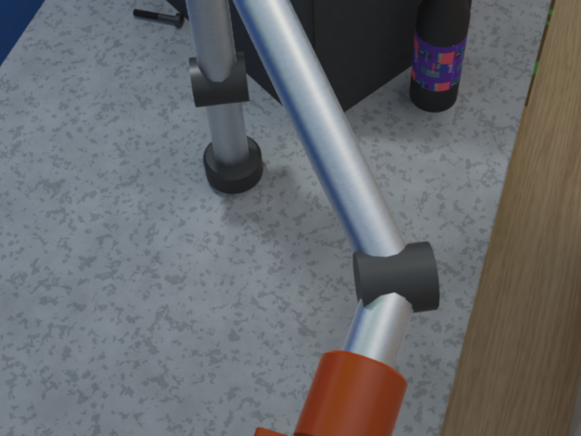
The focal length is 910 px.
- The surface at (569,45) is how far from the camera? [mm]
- 2146 mm
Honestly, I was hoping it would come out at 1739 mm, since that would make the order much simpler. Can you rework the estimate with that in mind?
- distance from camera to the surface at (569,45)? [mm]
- 2146 mm
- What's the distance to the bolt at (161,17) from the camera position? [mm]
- 1210 mm
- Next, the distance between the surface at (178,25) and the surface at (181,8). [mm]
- 29 mm
